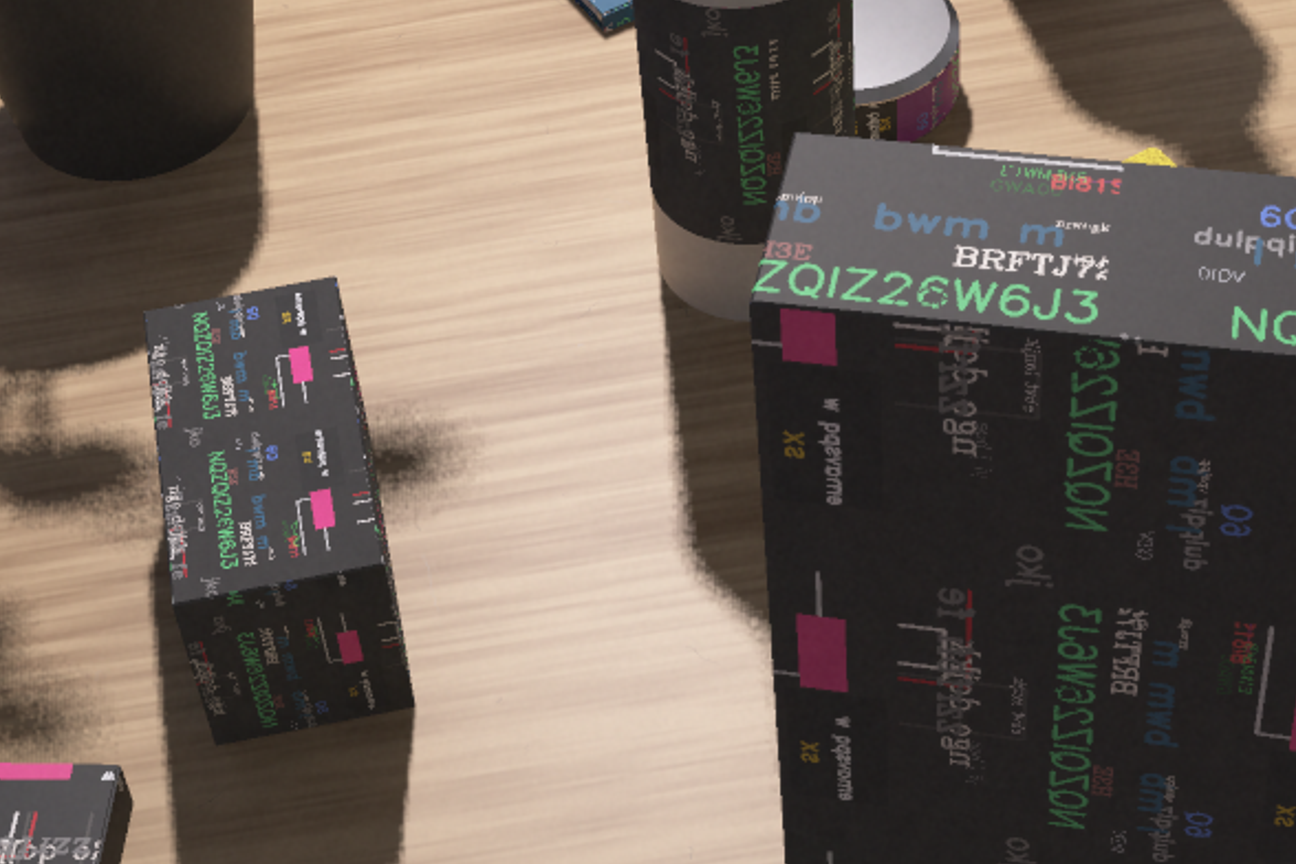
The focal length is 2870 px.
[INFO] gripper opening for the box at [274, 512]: 6.8 cm
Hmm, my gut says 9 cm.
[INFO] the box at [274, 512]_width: 6.8 cm
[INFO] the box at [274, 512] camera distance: 91.8 cm
